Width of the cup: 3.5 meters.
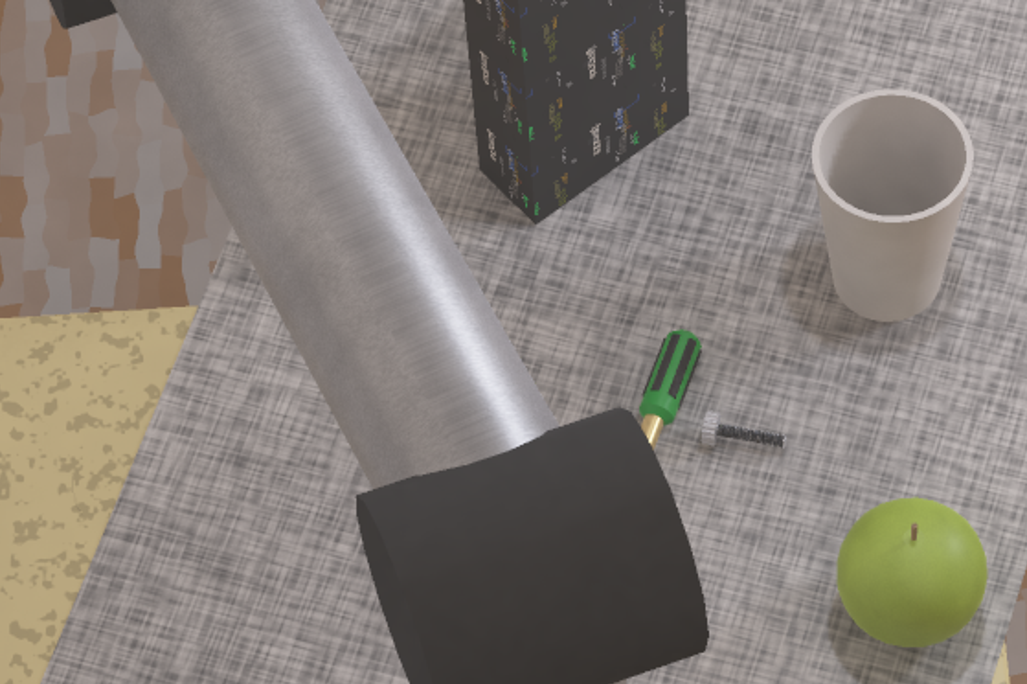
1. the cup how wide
Roughly 0.06 meters. The 3.5 meters figure must have the wrong number or unit.
